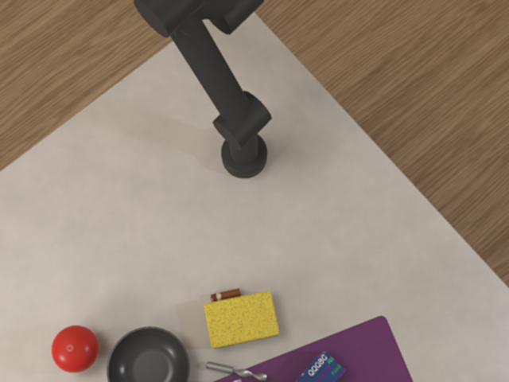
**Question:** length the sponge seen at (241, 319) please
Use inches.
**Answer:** 4.4

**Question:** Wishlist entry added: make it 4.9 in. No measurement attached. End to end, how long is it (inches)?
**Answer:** 4.4

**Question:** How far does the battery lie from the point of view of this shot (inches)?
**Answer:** 47.2

